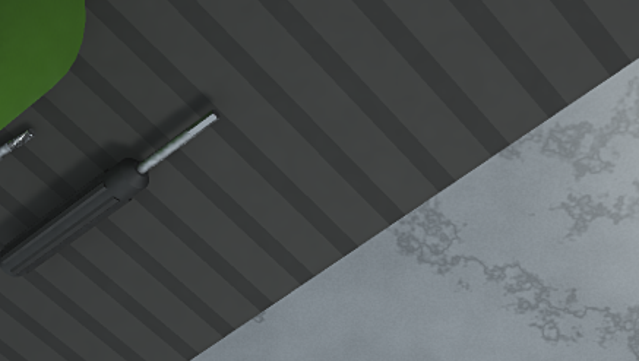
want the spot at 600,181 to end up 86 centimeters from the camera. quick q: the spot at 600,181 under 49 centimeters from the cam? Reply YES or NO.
YES
